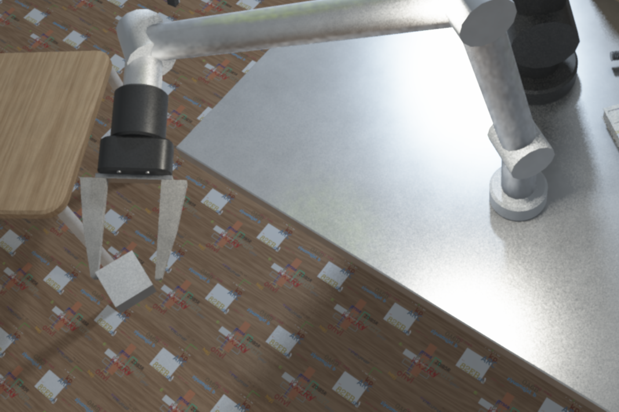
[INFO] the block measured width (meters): 0.05
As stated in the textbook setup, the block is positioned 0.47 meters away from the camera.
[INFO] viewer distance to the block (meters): 0.47
